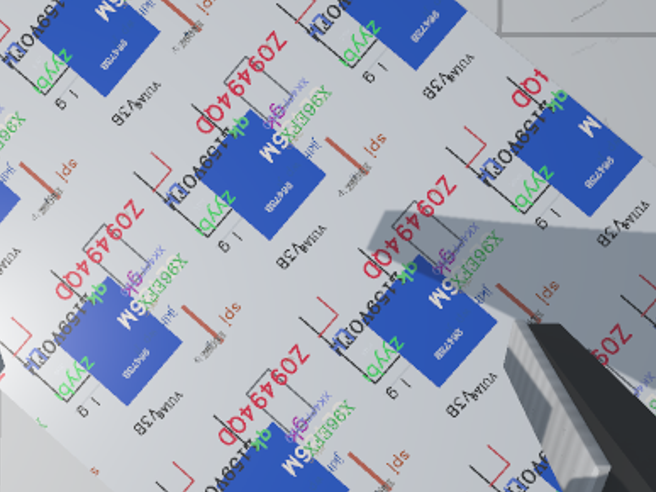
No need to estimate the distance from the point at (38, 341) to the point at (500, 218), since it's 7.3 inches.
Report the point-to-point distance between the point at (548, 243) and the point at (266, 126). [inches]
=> ~4.5 inches
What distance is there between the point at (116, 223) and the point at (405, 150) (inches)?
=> ~4.6 inches
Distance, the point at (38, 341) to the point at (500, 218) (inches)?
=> 7.3 inches
